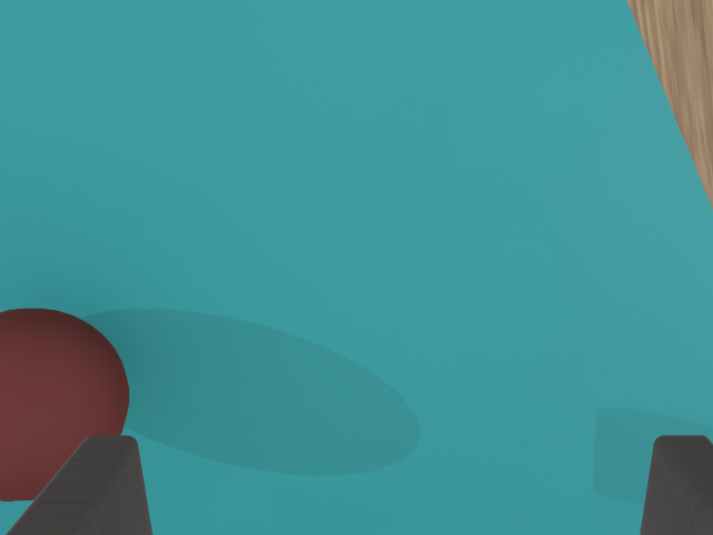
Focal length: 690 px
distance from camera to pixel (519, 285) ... 6 inches
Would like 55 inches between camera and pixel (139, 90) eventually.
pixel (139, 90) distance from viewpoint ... 6 inches
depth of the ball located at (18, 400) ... 5 inches
